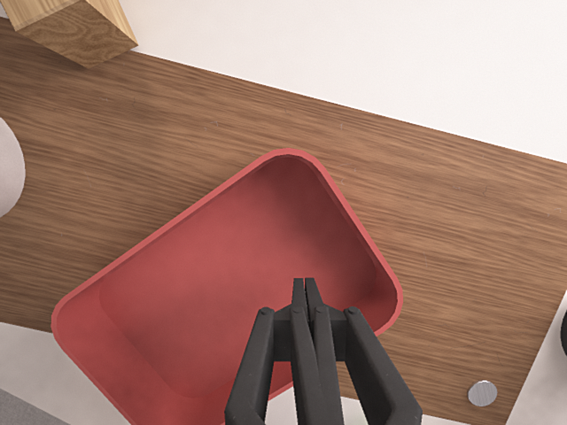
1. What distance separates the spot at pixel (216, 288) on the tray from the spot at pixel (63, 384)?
approximately 156 mm
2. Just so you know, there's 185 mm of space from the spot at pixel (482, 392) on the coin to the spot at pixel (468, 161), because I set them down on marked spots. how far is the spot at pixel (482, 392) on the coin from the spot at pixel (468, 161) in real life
185 mm
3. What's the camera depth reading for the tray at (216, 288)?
approximately 194 mm
